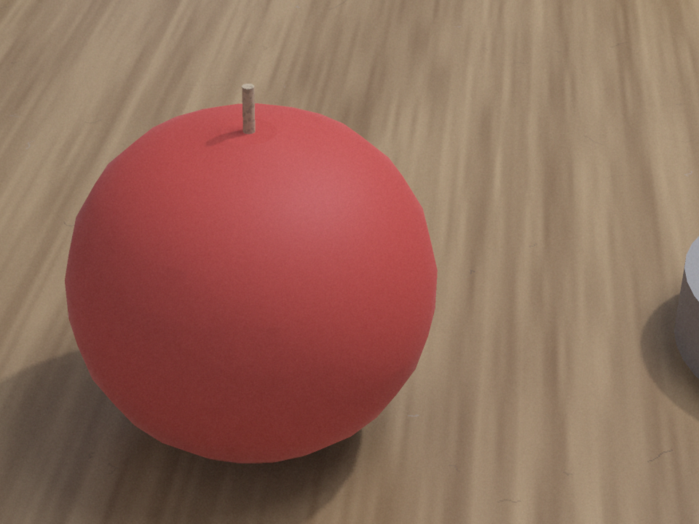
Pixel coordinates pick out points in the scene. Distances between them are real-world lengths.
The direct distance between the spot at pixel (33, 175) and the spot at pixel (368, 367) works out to 0.173 metres.
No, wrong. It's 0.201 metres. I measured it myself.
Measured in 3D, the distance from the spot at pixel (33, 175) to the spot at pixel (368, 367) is 0.201 metres.
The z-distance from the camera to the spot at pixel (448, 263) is 0.468 metres.
